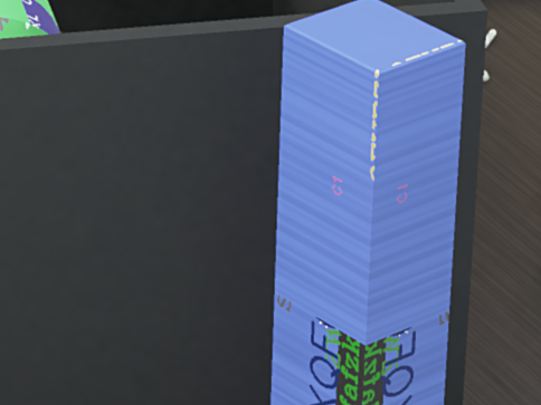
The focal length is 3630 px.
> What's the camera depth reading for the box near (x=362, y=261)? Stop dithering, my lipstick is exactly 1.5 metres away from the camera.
1.18 metres
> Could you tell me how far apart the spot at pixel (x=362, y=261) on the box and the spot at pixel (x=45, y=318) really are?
0.13 metres
